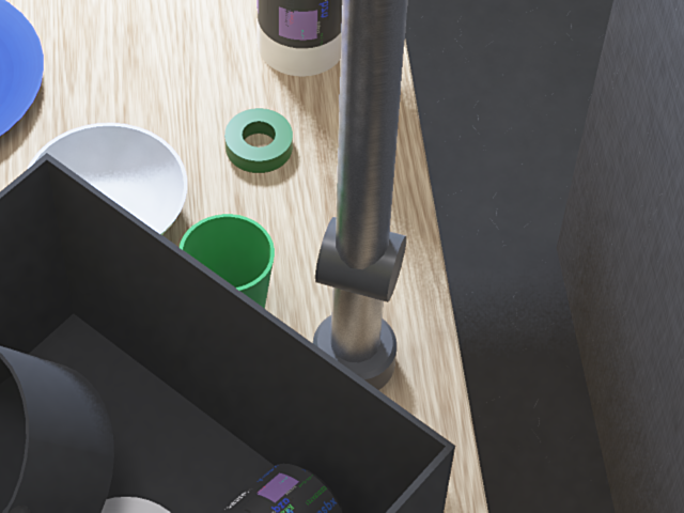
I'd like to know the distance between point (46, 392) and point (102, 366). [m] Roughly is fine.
0.2 m

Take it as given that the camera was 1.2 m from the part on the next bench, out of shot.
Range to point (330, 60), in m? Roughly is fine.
1.7 m

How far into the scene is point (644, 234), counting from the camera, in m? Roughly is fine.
2.1 m

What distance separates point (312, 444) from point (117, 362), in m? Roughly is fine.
0.2 m

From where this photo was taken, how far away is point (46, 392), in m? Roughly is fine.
1.3 m

